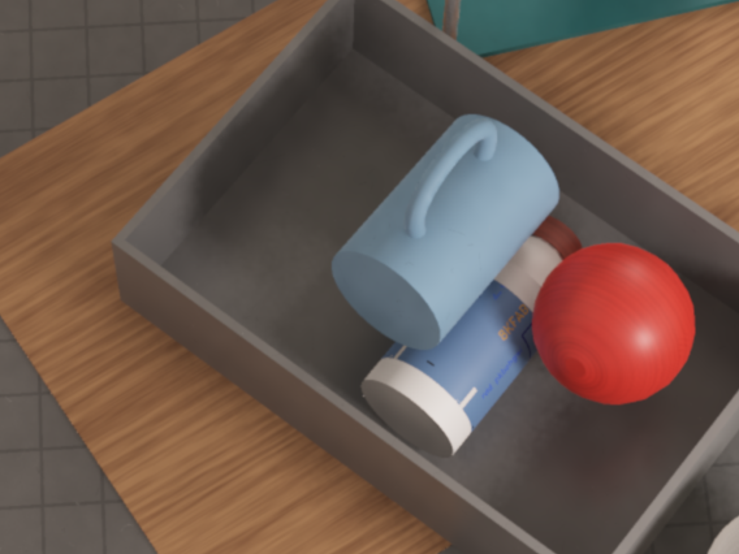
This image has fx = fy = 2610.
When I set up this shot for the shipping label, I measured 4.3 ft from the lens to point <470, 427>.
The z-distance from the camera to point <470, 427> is 4.3 ft.
